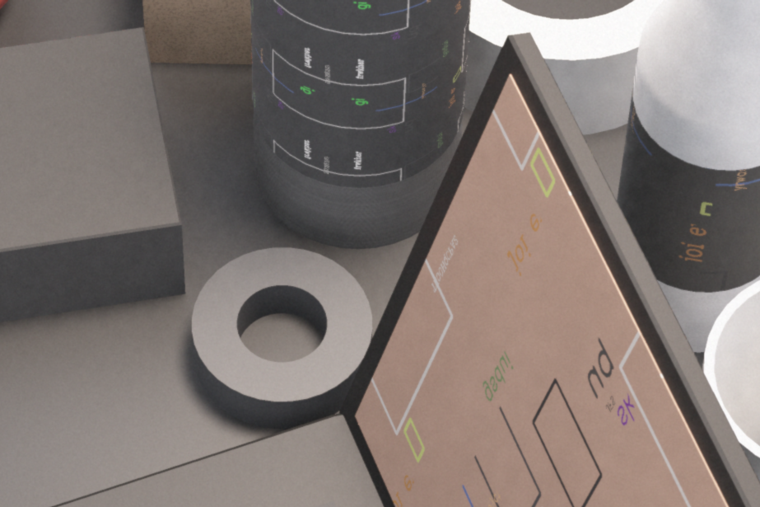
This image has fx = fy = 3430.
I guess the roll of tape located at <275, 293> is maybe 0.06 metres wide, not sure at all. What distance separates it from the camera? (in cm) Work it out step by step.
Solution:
True size ≈ 6.3 cm
Edges: (197, 300), (356, 371)
Apparent size = √((356 − 197)² + (371 − 300)²) = 174 px
Depth = focal length × true size ÷ apparent size = 3430 × 6.3 ÷ 174 = 124.2 cm
